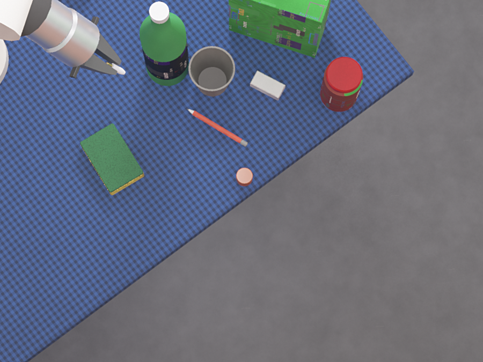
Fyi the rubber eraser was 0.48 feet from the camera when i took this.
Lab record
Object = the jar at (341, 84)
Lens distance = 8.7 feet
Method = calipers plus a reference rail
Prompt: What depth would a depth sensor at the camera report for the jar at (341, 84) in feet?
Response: The distance from the camera to the jar at (341, 84) is 8.7 feet.

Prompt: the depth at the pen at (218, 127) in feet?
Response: In camera coordinates, the pen at (218, 127) has a depth of 9.1 feet.

